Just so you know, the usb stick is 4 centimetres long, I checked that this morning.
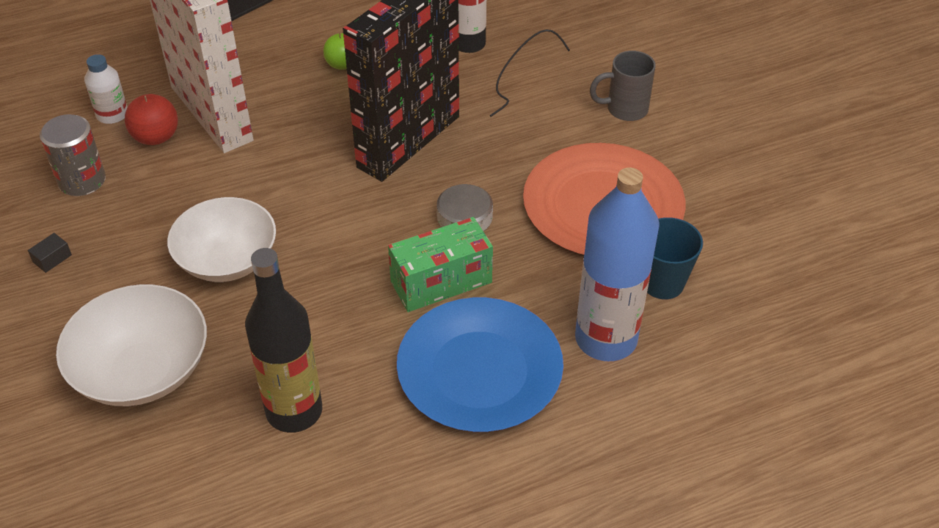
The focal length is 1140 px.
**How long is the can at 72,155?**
12 centimetres

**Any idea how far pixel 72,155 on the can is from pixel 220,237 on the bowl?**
25 centimetres

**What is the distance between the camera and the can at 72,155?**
172 centimetres

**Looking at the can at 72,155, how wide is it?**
7 centimetres

